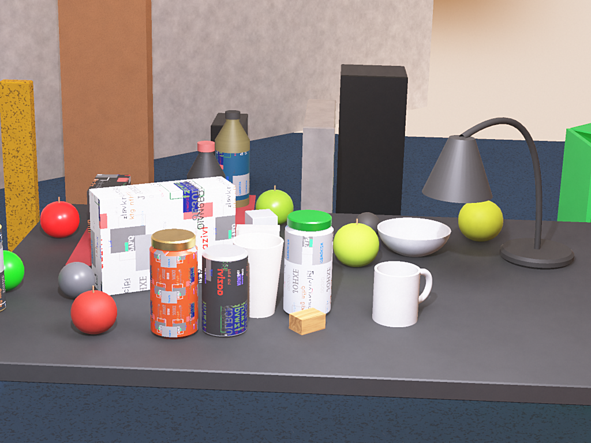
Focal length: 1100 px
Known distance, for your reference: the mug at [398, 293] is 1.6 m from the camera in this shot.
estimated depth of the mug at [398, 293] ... 1.6 m
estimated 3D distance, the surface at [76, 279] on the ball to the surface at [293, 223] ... 0.3 m
